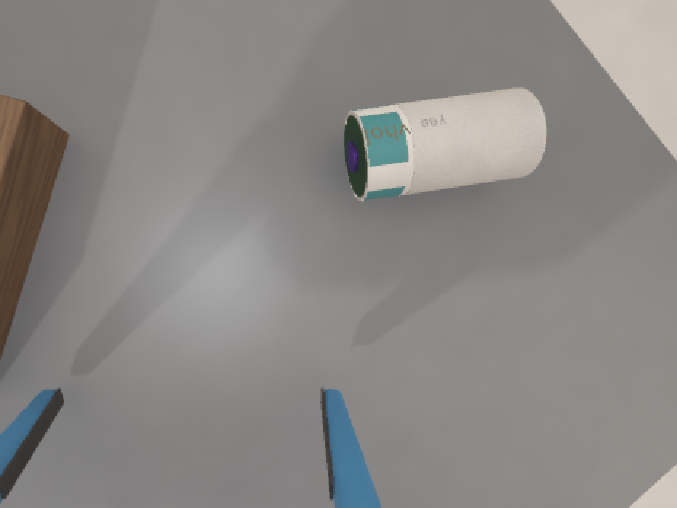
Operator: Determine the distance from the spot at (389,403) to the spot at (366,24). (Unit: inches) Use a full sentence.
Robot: The distance from the spot at (389,403) to the spot at (366,24) is 4.8 in.
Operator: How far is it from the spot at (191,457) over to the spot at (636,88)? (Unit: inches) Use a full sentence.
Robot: The straight-line distance between the spot at (191,457) and the spot at (636,88) is 7.4 in.
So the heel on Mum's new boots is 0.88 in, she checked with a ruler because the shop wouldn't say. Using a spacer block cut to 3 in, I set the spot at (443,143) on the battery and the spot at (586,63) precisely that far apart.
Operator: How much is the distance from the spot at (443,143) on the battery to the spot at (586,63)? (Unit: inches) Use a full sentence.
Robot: Going straight from the spot at (443,143) on the battery to the spot at (586,63) covers 3 in.
